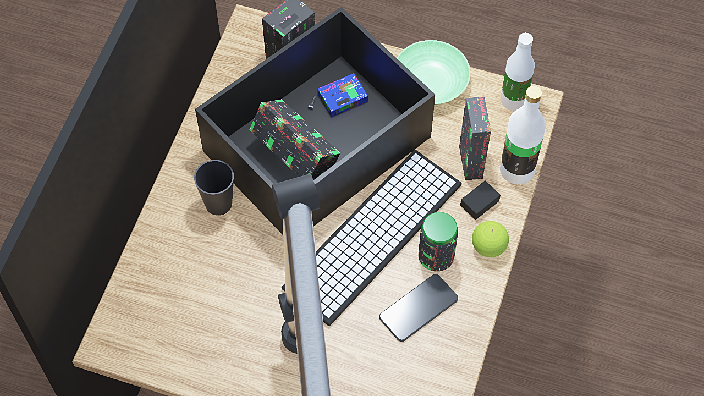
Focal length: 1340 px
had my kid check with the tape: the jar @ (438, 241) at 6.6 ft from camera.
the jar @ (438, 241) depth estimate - 6.6 ft
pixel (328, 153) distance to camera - 6.9 ft
